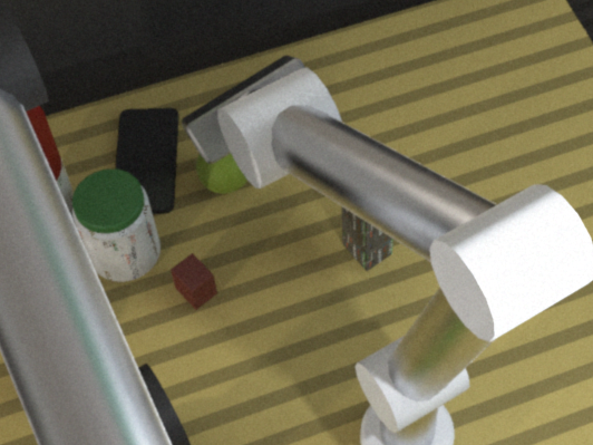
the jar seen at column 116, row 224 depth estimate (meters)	1.366
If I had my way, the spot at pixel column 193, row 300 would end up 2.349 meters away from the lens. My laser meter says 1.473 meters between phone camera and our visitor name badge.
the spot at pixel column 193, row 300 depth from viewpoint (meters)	1.426
